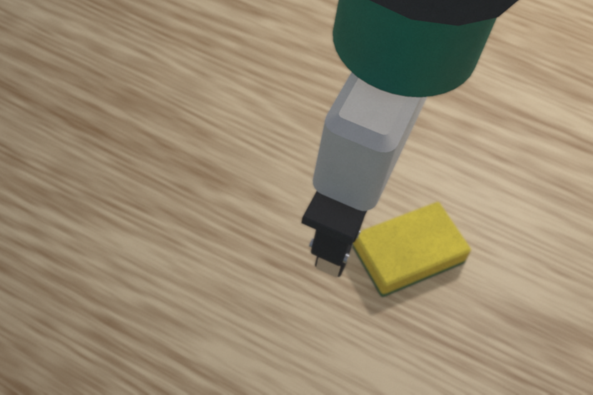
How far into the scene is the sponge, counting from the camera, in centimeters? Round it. 65 cm.
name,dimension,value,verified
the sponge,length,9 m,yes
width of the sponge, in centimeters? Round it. 6 cm.
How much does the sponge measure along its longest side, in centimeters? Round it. 9 m can't be right. It looks like about 9 cm.
